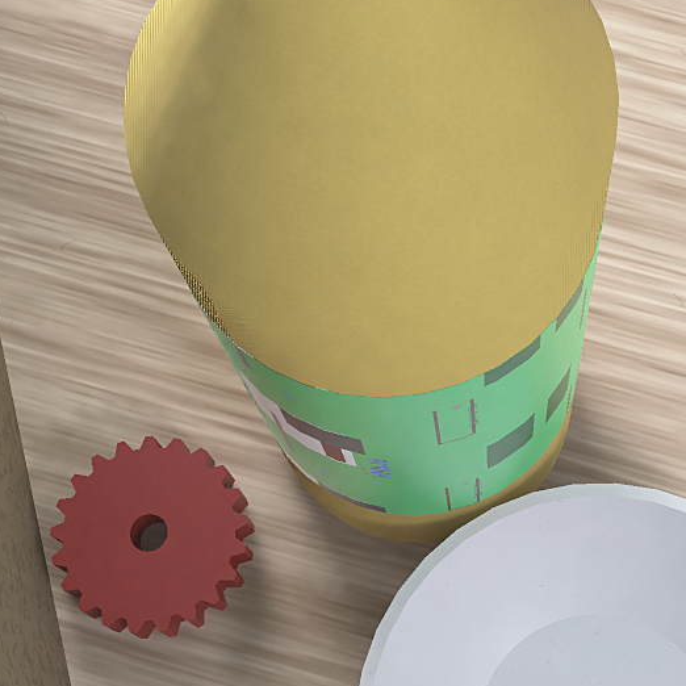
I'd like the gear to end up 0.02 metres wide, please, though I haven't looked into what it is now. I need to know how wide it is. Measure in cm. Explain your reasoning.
Depth ≈ 41.6 cm
Opposite edges: (78, 597), (231, 475)
Apparent size = √((231 - 78)² + (597 - 475)²) = 196 px
Focal length ≈ 1720 px
Real size = depth × apparent size / focal length = 41.6 × 196 / 1720 = 4.7 cm
